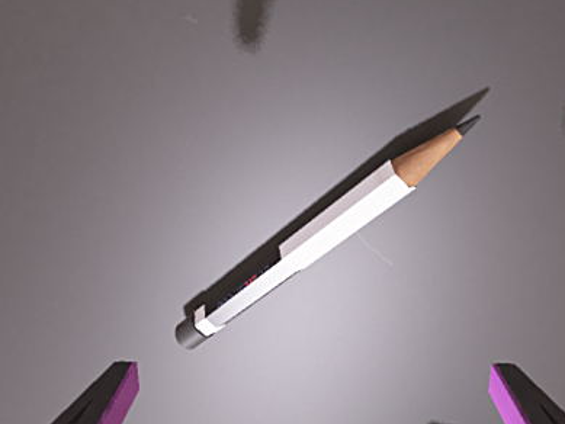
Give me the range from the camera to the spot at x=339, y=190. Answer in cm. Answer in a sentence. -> Relative to the camera, the spot at x=339, y=190 sits at a depth of 15.2 cm.
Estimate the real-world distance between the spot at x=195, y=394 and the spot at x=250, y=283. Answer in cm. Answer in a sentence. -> Measured in 3D, the distance from the spot at x=195, y=394 to the spot at x=250, y=283 is 8.1 cm.
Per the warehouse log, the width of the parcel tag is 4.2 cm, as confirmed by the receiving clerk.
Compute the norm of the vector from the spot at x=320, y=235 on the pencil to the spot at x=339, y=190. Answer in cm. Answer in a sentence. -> From the spot at x=320, y=235 on the pencil to the spot at x=339, y=190 it is 1.5 cm.
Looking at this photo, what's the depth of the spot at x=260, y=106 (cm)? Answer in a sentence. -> The distance from the camera to the spot at x=260, y=106 is 14.4 cm.
